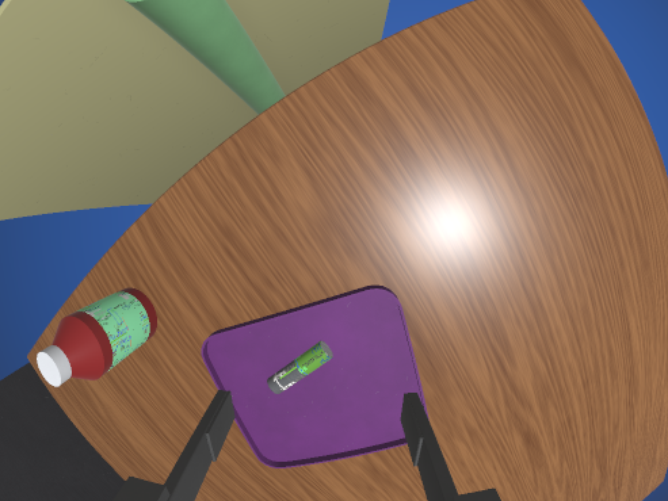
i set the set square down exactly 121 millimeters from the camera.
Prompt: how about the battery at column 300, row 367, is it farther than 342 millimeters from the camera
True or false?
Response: False

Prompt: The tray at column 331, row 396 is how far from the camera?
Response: Approximately 284 millimeters

